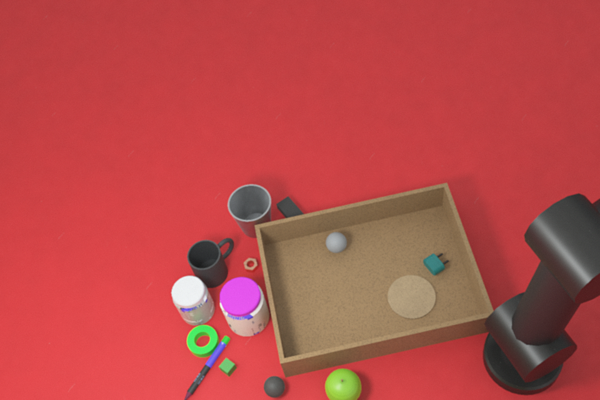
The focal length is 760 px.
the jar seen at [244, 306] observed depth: 1.42 meters.
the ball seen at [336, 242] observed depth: 1.54 meters.
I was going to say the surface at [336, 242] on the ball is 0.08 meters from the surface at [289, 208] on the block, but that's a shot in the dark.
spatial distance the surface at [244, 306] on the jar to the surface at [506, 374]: 0.49 meters.
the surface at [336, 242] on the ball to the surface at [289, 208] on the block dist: 0.15 meters.
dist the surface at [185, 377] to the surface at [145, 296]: 0.2 meters.
